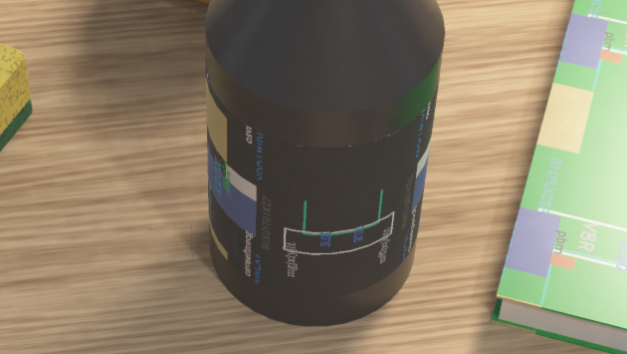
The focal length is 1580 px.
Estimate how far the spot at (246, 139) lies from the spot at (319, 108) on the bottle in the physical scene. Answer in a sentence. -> My estimate is 2.8 cm.
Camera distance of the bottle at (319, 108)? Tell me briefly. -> 40.7 cm from the camera.
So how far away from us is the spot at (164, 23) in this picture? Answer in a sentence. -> The camera is 56.2 cm from the spot at (164, 23).
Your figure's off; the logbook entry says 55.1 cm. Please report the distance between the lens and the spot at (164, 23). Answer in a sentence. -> The stated value is 55.1 cm.
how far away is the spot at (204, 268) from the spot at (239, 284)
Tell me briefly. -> 1.8 cm
